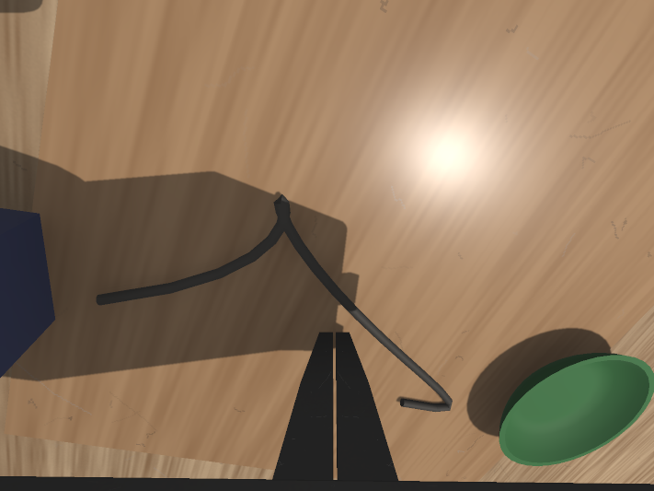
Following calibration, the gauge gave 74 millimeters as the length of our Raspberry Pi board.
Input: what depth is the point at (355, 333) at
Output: 142 millimeters.
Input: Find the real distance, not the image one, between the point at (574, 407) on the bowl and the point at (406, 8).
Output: 214 millimeters.
